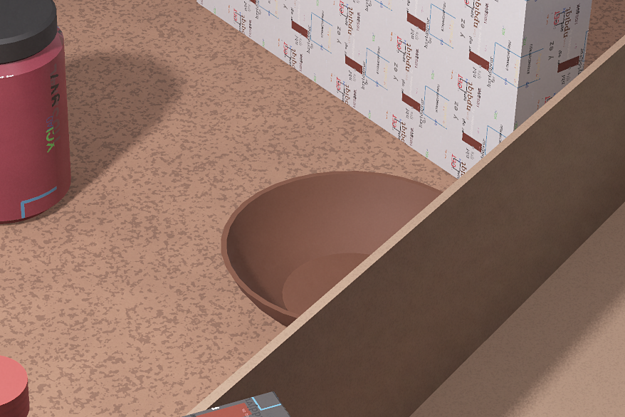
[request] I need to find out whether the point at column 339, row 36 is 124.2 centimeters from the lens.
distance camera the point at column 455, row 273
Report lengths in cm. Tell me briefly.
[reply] 93.5 centimeters.
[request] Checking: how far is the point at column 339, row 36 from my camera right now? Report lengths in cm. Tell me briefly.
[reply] That's 117.5 centimeters.
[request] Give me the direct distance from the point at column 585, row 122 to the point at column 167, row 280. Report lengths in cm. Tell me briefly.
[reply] approx 23.6 centimeters
